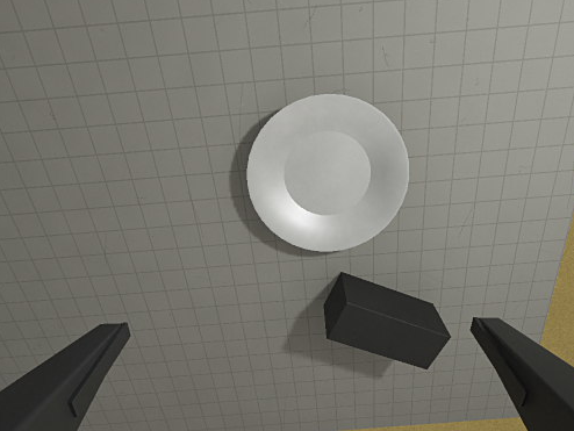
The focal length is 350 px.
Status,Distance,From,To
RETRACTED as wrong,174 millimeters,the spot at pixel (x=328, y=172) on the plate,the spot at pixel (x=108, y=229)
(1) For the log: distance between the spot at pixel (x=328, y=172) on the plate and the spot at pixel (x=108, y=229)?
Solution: 241 millimeters
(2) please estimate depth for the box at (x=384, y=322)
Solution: 351 millimeters
